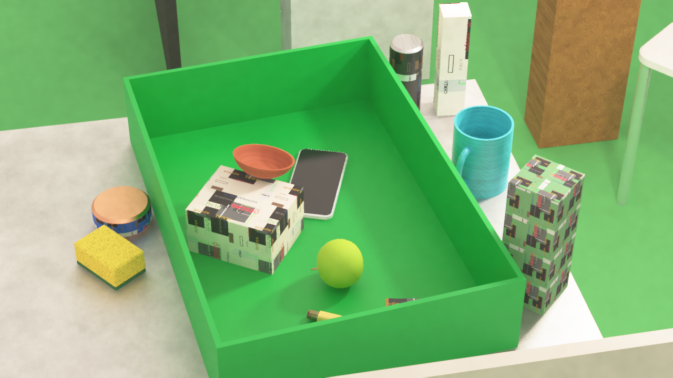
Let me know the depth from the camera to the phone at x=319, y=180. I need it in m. The distance between the lens and the phone at x=319, y=180 is 2.01 m.
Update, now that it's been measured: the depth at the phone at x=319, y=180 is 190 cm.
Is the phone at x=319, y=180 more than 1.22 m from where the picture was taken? Yes
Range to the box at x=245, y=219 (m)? The camera sees the box at x=245, y=219 at a depth of 1.73 m.
